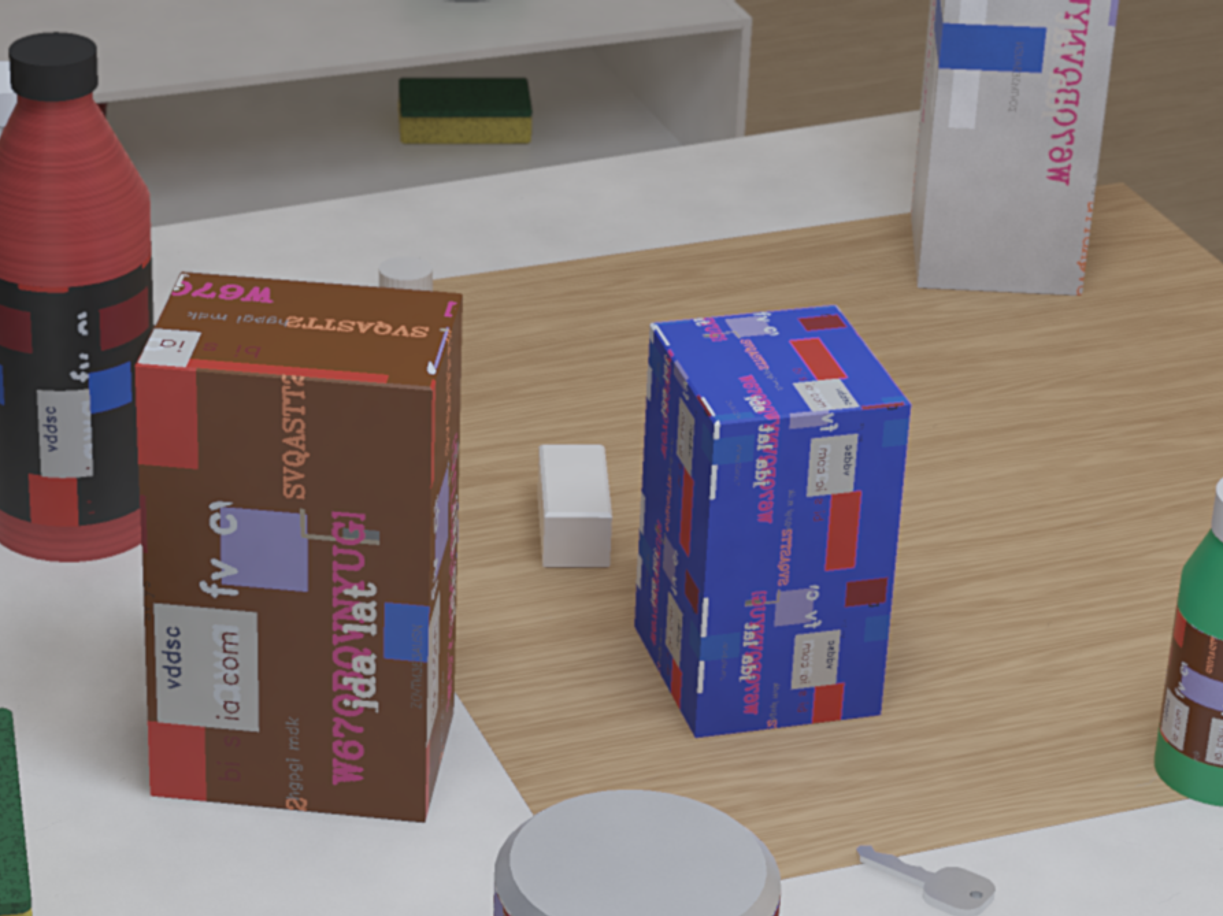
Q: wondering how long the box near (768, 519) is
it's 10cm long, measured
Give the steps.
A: True span ≈ 10.0 cm (given)
Answer: 10.0 cm
